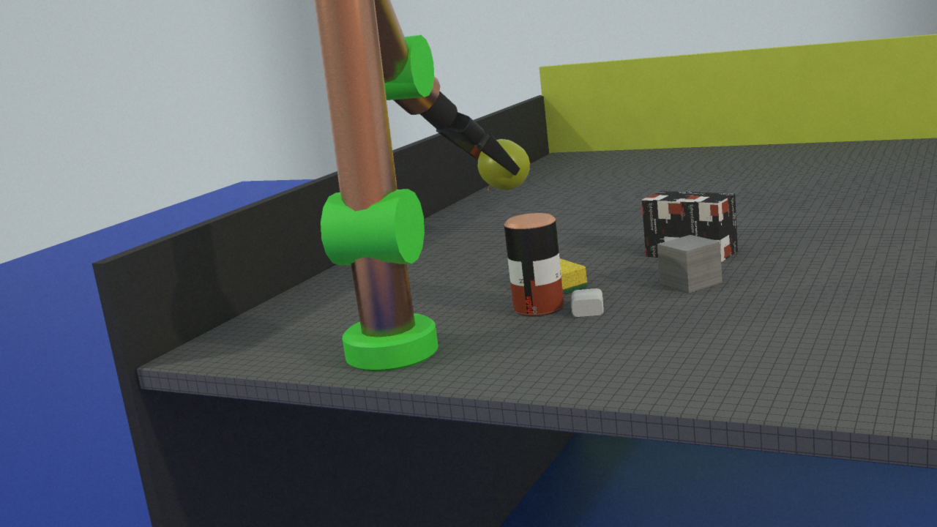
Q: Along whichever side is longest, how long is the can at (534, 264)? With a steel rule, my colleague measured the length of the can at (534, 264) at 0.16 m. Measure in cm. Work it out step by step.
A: Physical span ≈ 16.0 cm, as given
No estimate is needed, so the answer is 16.0 cm.
